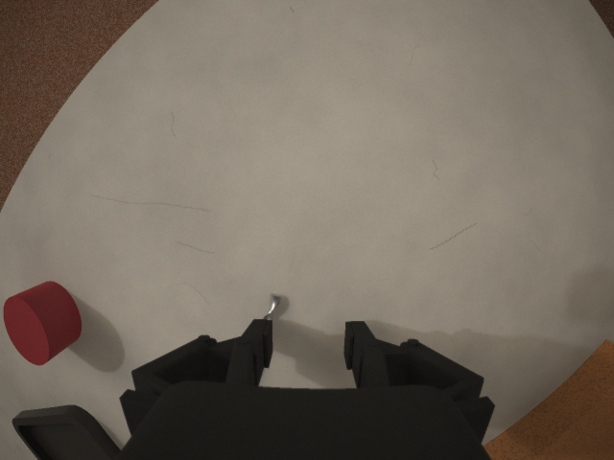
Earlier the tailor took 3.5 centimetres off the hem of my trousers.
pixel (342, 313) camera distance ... 14.3 centimetres
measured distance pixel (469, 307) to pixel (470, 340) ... 2 centimetres
